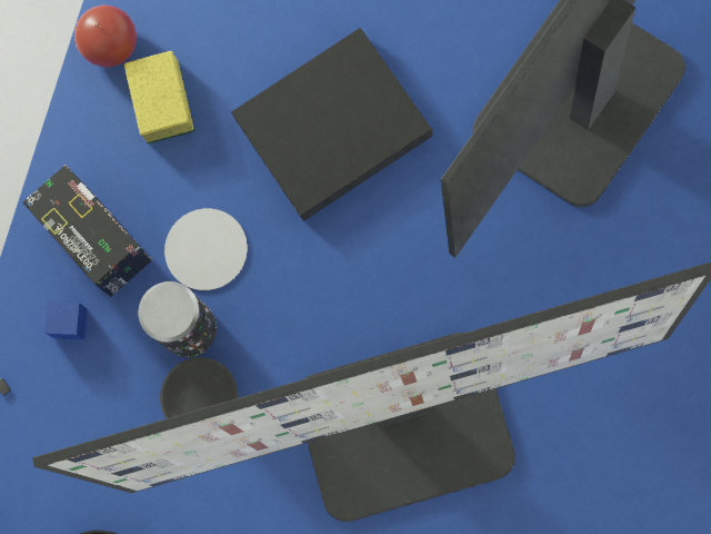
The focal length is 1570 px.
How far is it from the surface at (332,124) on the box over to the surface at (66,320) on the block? Measured point to point, the surface at (332,124) on the box and the surface at (66,320) on the block are 1.2 feet apart.
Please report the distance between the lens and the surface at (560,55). Relative to the camera, the surface at (560,55) sits at a depth of 4.9 feet.
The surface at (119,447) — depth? The distance from the camera to the surface at (119,447) is 4.3 feet.
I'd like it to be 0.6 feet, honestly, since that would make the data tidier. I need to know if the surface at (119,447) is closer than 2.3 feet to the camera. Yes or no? no
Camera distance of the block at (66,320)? The block at (66,320) is at a depth of 5.8 feet.
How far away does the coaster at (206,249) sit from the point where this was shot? The distance between the lens and the coaster at (206,249) is 6 feet.
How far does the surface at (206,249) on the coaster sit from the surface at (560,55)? From the surface at (206,249) on the coaster to the surface at (560,55) it is 1.7 feet.
